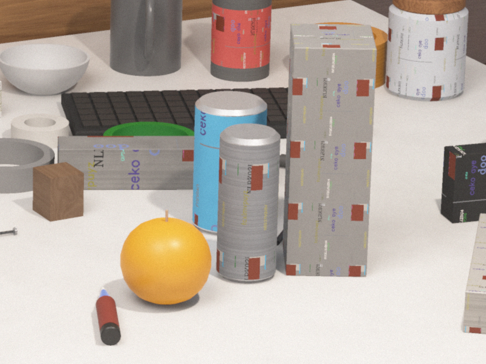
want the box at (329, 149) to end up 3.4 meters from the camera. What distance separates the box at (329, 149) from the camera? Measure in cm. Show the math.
Actual span ≈ 7.5 cm
Opposite edges: (286, 148), (372, 151)
Apparent span = √((372 − 286)² + (151 − 148)²) = 86 px
Focal length ≈ 2920 px
Distance from the camera = focal length × actual span ÷ apparent span = 2920 × 7.5 ÷ 86 = 254.7 cm
